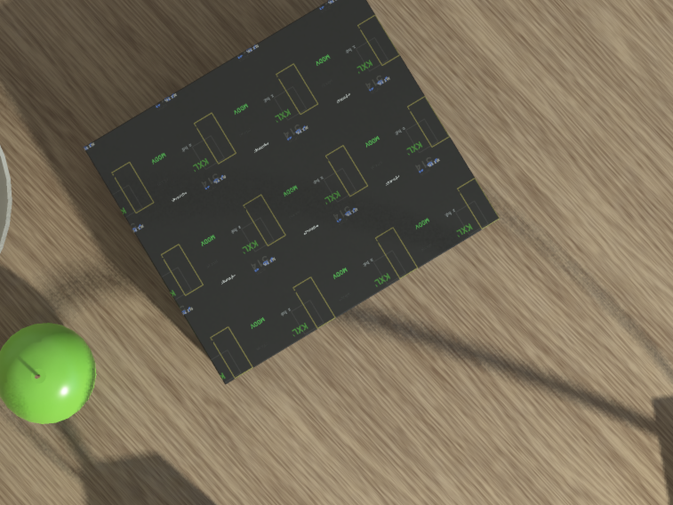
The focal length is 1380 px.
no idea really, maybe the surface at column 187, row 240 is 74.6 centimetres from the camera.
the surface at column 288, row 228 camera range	97.5 centimetres
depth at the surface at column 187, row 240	97 centimetres
